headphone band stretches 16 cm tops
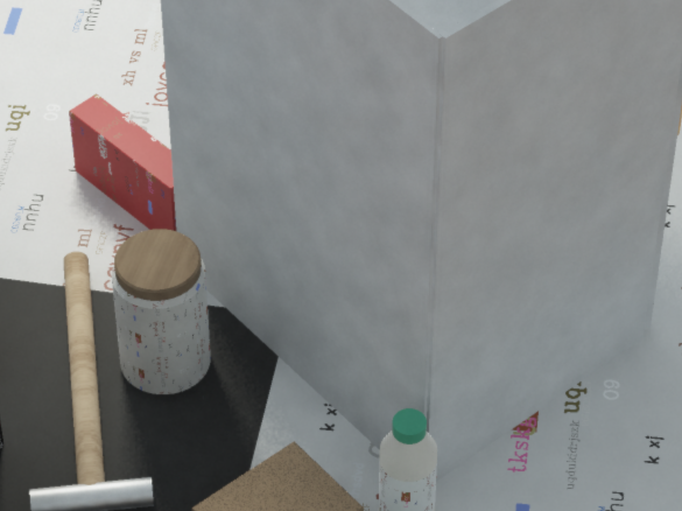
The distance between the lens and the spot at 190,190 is 231 cm.
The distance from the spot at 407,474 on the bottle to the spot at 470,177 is 31 cm.
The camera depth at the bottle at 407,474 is 213 cm.
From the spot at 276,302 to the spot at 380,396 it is 15 cm.
